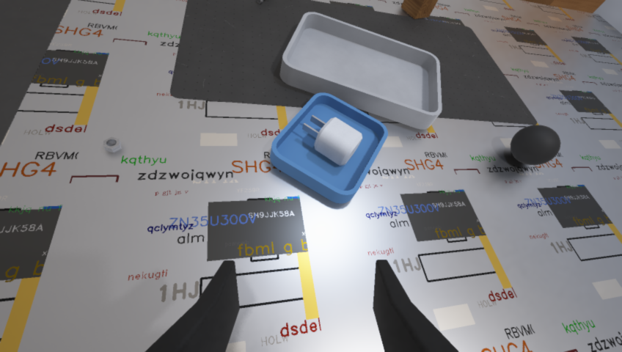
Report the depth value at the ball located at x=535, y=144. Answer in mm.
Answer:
276 millimetres
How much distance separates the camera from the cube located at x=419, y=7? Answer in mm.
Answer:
416 millimetres
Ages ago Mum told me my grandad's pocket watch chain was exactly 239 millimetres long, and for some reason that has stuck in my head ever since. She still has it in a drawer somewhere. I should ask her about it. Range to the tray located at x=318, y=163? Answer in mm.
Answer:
242 millimetres
